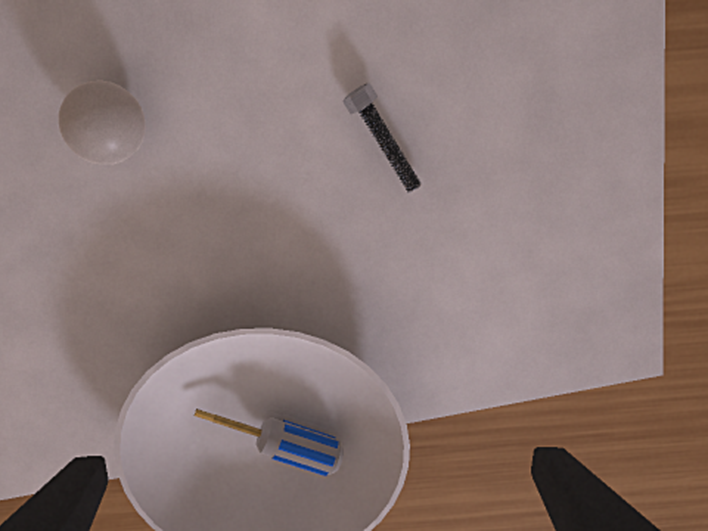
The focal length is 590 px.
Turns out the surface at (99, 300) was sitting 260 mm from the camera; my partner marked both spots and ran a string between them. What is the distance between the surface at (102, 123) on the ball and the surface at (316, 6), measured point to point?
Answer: roughly 90 mm
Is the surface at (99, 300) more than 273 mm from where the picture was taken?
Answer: no
